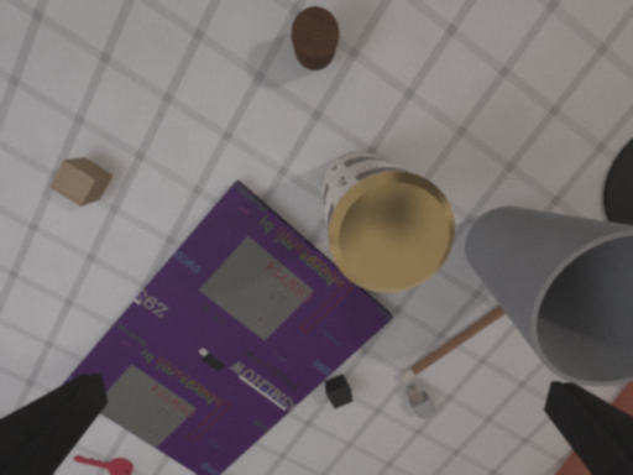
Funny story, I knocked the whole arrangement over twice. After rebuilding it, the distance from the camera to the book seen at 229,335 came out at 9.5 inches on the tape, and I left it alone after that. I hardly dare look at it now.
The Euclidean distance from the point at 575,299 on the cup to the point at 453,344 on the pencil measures 3.2 inches.
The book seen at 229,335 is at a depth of 9.5 inches.
